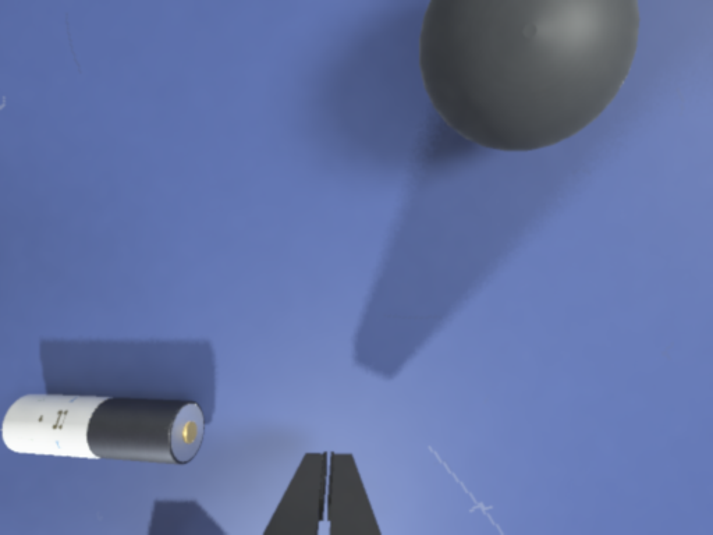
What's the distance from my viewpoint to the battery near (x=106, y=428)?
Around 0.17 metres

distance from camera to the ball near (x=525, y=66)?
Around 0.087 metres

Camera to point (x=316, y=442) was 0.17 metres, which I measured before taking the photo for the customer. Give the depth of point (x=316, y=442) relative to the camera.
0.17 metres

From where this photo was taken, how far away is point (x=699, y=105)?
Around 0.116 metres

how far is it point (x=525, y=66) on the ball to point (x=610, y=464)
Around 0.119 metres

